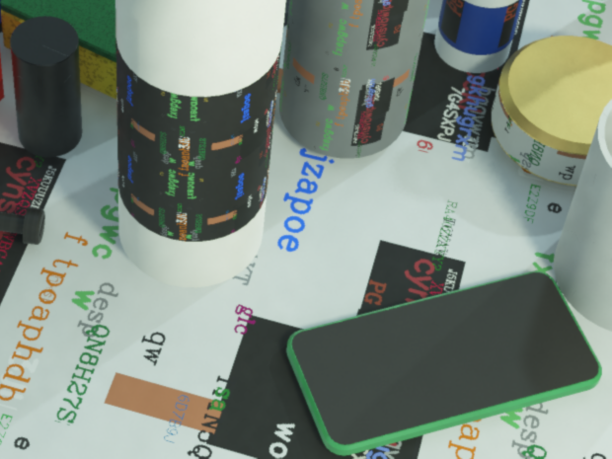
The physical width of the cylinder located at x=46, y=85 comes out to 3 cm.
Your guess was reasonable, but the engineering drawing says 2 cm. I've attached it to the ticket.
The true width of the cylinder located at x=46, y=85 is 2 cm.
